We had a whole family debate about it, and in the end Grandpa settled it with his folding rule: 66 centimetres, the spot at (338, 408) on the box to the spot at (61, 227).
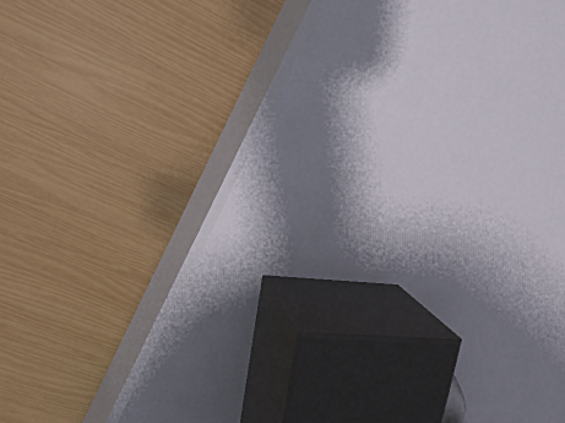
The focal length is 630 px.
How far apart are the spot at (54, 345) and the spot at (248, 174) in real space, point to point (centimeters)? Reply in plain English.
The distance from the spot at (54, 345) to the spot at (248, 174) is 69.3 cm.
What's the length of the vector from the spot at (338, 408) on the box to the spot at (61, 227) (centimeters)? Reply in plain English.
The Euclidean distance from the spot at (338, 408) on the box to the spot at (61, 227) measures 66 cm.
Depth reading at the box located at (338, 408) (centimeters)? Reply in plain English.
The range from the camera to the box located at (338, 408) is 11.4 cm.
